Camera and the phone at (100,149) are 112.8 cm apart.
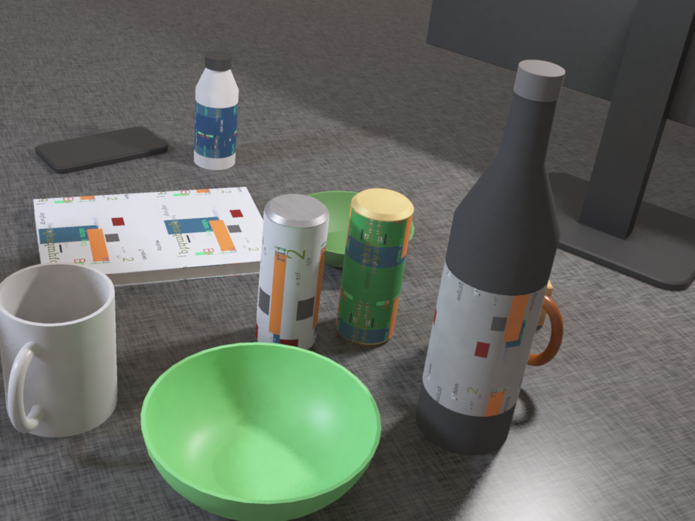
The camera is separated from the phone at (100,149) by 112.8 cm.
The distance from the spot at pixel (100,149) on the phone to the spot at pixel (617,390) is 66.1 cm.
